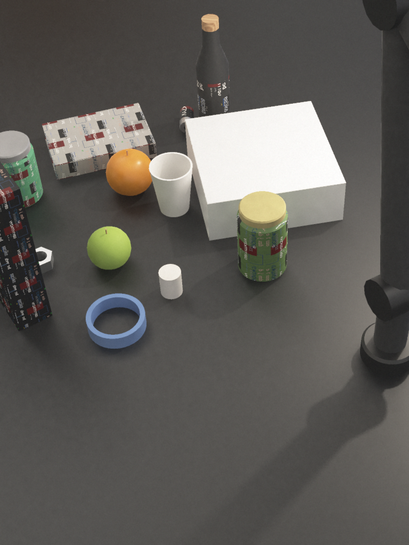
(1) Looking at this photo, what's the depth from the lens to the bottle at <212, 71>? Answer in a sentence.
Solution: The bottle at <212, 71> sits 165.4 cm from the camera.
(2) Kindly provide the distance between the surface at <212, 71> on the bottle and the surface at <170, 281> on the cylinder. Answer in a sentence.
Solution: The distance from the surface at <212, 71> on the bottle to the surface at <170, 281> on the cylinder is 43.3 cm.
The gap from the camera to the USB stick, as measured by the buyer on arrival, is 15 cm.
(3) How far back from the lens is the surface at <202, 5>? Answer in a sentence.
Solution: The surface at <202, 5> is at a depth of 207.3 cm.
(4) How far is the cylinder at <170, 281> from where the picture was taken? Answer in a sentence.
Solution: The distance from the camera to the cylinder at <170, 281> is 144.5 cm.
